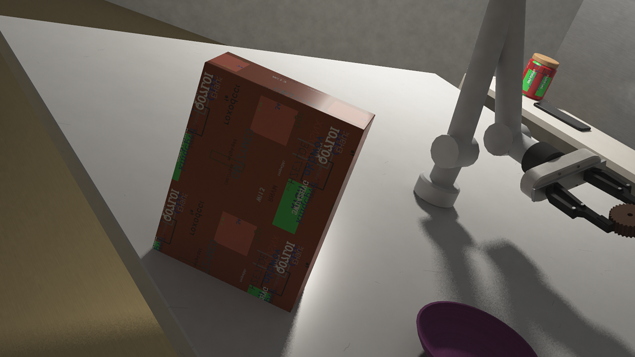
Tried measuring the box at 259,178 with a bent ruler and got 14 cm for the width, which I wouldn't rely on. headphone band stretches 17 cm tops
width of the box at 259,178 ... 17.2 cm
